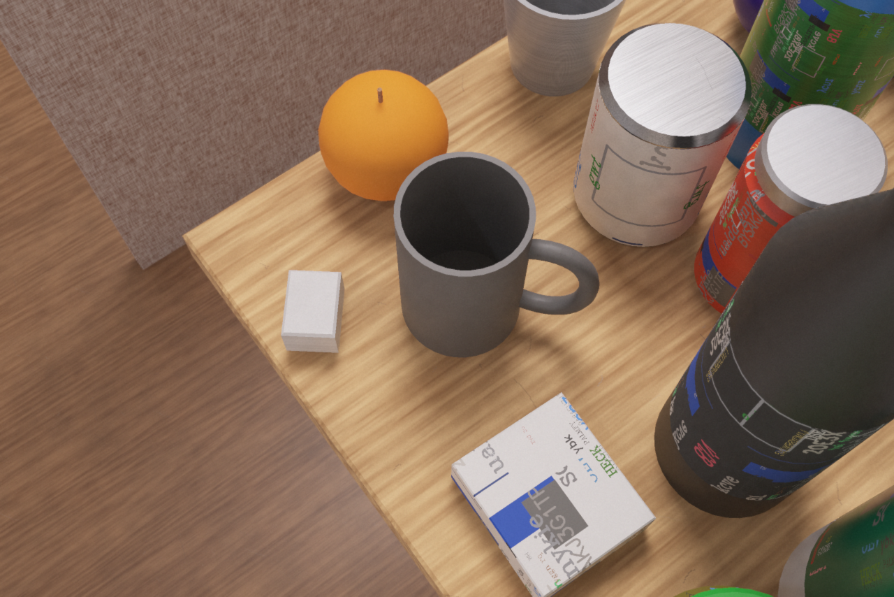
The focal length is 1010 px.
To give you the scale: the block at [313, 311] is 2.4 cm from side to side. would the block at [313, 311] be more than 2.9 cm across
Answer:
No.
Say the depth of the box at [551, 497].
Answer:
38.6 cm.
